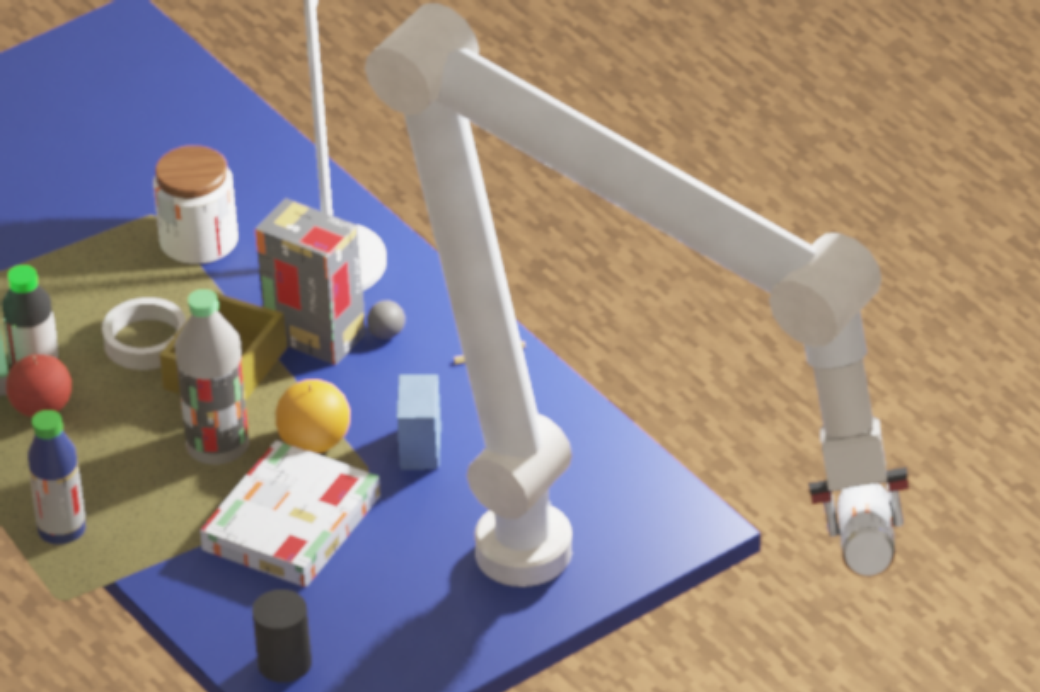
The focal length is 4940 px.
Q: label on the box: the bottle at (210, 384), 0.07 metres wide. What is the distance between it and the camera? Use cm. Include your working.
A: Actual size = 7.0 cm (your figure)
Opposite edges: (180, 379), (241, 373)
Size in the image = √((241 - 180)² + (379 - 373)²) = 61 px
Depth = focal length × actual size / size in the image = 4940 × 7.0 / 61 = 566.9 cm
